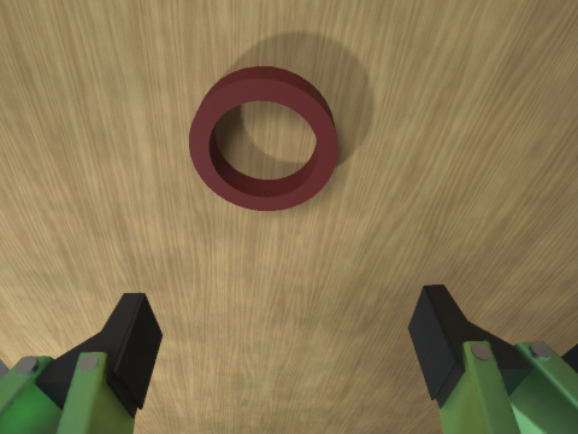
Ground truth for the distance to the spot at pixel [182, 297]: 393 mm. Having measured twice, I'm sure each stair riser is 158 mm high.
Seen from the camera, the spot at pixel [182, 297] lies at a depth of 393 mm.
